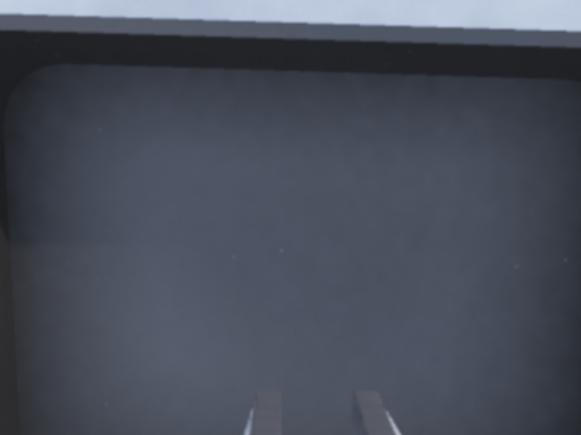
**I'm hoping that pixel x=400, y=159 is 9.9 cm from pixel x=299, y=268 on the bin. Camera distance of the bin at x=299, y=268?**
23.7 cm.

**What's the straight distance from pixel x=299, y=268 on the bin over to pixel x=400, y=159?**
6.9 cm.

